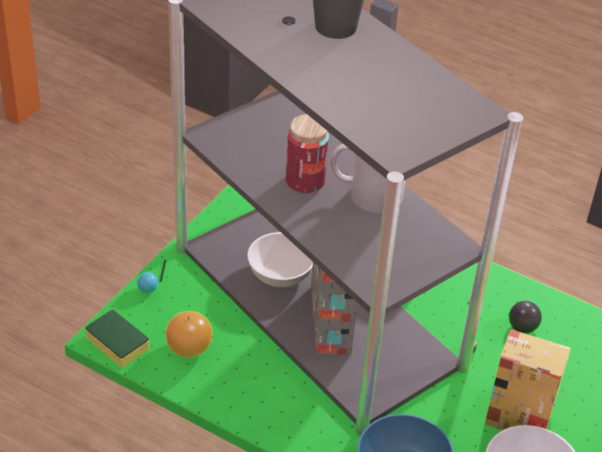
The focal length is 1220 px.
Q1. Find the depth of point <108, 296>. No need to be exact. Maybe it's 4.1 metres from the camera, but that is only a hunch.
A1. about 3.1 metres

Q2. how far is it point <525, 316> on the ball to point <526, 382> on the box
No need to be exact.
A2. about 0.2 metres

